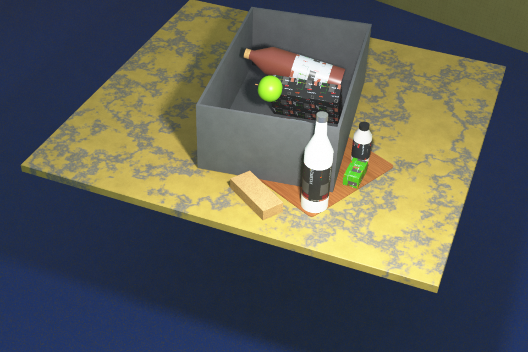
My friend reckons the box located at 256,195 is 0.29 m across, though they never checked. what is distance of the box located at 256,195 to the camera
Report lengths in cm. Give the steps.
Physical span ≈ 7.4 cm
Edge pixels: (247, 204), (265, 186)
Span in the image = √((265 − 247)² + (204 − 186)²) = 25 px
Focal length ≈ 810 px
Distance = focal length × physical span / span in the image = 810 × 7.4 / 25 = 239.8 cm
